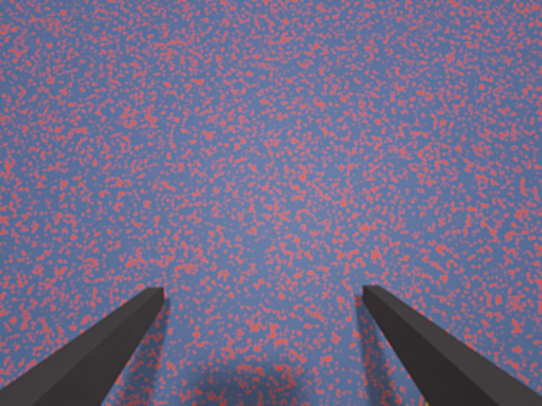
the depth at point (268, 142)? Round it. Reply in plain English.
Point (268, 142) has a depth from the camera of 20 centimetres.
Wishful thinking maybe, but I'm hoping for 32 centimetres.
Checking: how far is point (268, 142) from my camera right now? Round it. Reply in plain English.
The depth at point (268, 142) is 20 centimetres.
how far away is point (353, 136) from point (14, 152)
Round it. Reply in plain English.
The Euclidean distance from point (14, 152) to point (353, 136) measures 20 centimetres.
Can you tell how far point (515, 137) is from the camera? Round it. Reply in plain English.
In camera coordinates, point (515, 137) has a depth of 20 centimetres.
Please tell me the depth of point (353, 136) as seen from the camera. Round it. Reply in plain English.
Seen from the camera, point (353, 136) lies at a depth of 20 centimetres.
